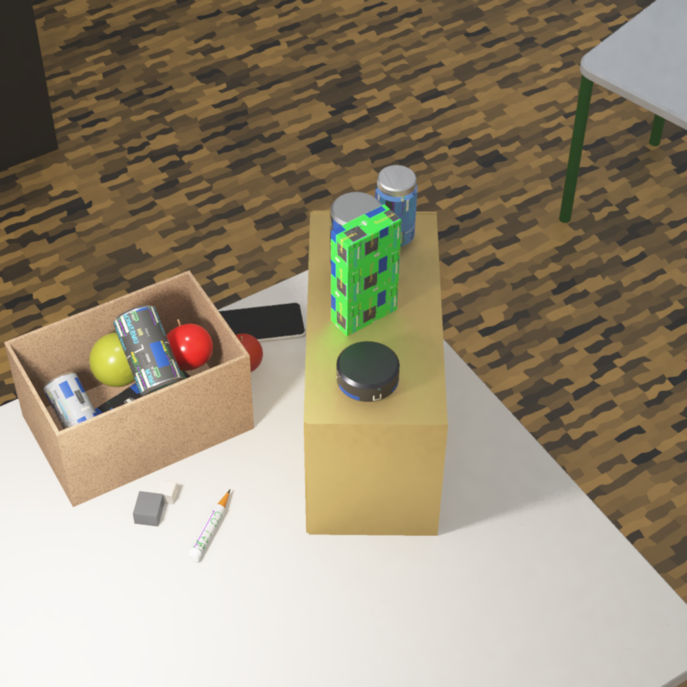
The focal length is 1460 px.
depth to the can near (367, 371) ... 1.95 m
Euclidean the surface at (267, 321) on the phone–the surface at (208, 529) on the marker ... 0.42 m
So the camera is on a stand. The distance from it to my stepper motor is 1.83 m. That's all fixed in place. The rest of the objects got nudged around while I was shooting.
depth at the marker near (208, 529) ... 2.11 m
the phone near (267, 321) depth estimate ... 2.39 m
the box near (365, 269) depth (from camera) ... 1.96 m
